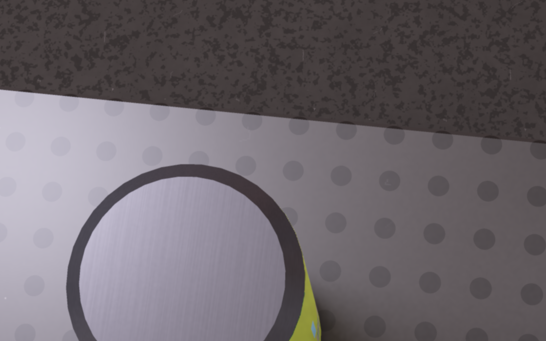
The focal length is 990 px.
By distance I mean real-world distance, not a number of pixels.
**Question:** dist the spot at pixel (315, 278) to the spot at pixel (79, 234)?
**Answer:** 13.9 cm

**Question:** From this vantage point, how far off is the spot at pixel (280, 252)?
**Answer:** 21.3 cm

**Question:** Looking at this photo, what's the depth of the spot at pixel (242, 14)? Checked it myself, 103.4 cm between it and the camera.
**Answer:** 103.4 cm

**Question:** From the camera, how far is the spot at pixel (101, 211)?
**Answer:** 21.2 cm

